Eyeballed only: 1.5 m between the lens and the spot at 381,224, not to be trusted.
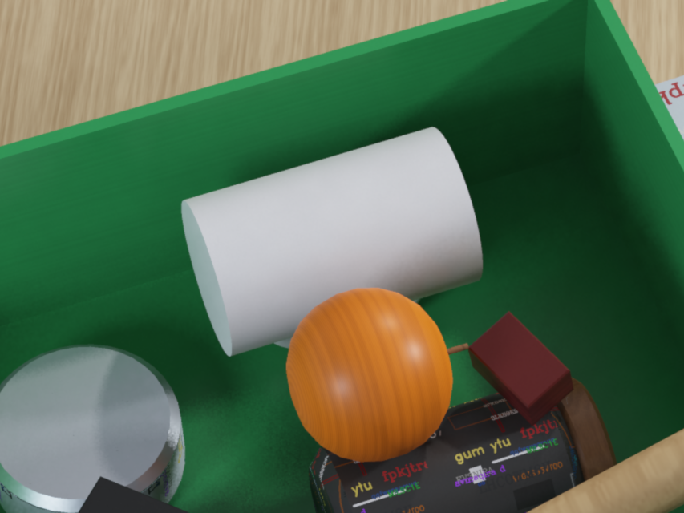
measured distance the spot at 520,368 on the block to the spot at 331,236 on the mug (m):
0.1
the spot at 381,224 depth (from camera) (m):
1.27
